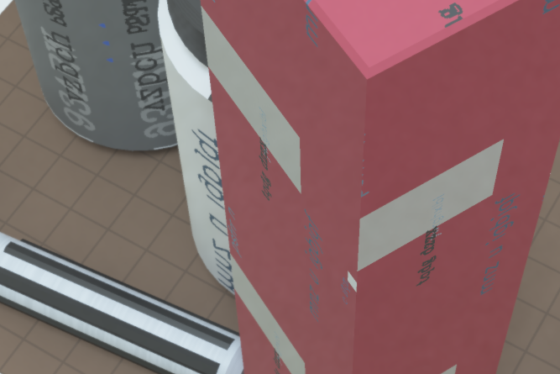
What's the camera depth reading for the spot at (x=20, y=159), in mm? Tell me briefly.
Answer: Estimated at 387 millimeters.
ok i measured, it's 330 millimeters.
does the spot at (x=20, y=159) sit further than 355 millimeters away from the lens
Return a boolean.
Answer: false
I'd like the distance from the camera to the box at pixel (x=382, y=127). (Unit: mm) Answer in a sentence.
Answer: It's 145 millimeters away.
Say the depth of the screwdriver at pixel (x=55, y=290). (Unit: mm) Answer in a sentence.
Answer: The camera is 296 millimeters from the screwdriver at pixel (x=55, y=290).
